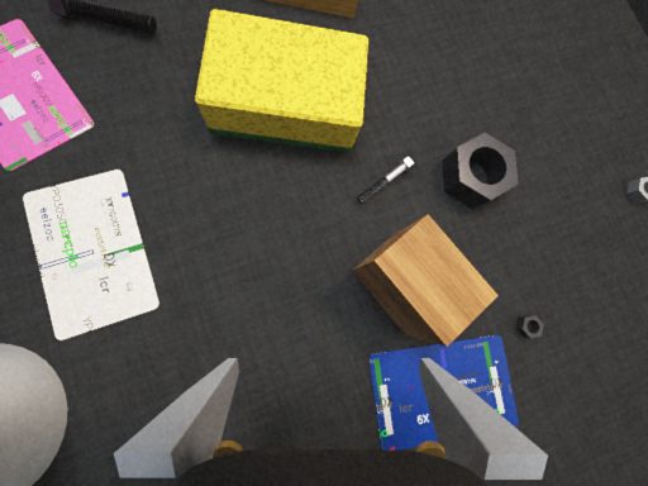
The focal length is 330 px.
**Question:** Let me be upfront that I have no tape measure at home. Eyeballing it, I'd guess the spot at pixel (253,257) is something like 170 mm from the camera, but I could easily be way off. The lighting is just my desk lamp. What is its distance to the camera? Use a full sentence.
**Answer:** In camera coordinates, the spot at pixel (253,257) has a depth of 195 mm.

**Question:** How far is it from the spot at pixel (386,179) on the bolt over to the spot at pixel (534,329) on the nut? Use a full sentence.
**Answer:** The direct distance between the spot at pixel (386,179) on the bolt and the spot at pixel (534,329) on the nut works out to 133 mm.

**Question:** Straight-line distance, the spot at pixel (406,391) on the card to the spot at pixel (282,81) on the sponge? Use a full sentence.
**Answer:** The 3D distance between the spot at pixel (406,391) on the card and the spot at pixel (282,81) on the sponge comes to 190 mm.

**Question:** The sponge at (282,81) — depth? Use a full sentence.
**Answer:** Measured from the camera, the sponge at (282,81) is 179 mm away.

